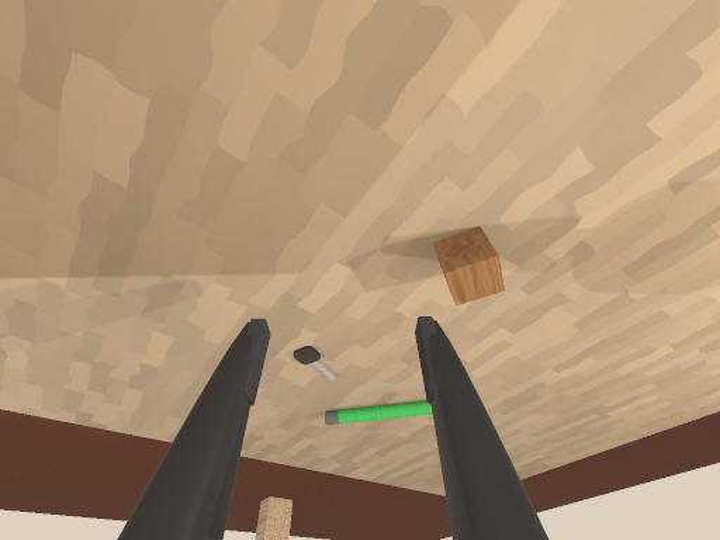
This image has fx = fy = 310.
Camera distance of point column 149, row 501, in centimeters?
8.3
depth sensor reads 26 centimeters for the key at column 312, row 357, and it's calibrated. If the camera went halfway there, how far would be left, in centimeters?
13
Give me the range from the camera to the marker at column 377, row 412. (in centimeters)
31.5
